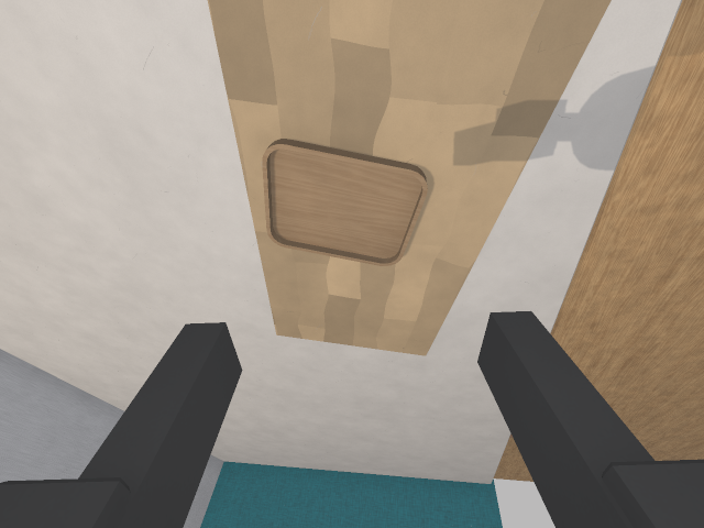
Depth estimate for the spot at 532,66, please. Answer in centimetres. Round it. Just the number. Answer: 19
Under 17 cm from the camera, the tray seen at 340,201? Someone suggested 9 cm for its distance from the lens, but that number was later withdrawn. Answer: No
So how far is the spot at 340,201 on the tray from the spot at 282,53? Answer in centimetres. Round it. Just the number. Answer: 12
